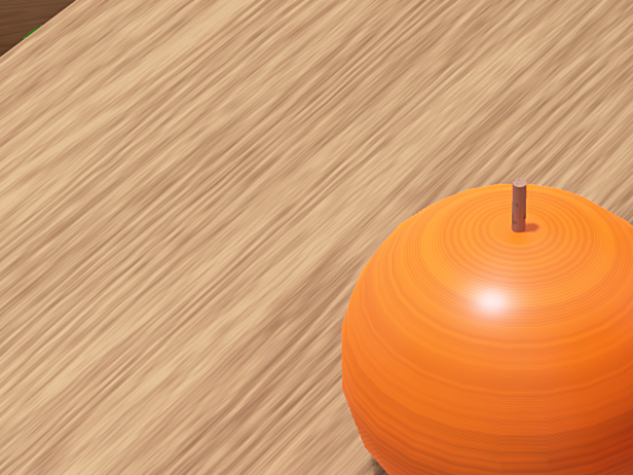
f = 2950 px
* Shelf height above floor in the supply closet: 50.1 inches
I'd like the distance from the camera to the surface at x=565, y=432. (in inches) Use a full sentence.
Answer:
The distance between the lens and the surface at x=565, y=432 is 20 inches.
